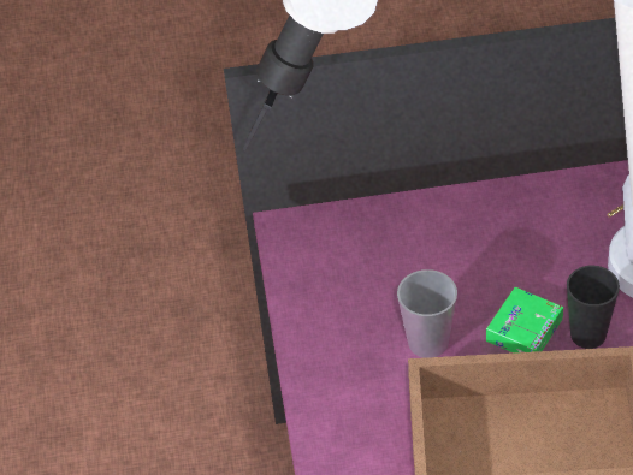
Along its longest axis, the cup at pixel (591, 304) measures 0.11 m.
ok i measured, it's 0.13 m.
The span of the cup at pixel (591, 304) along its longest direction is 0.13 m.
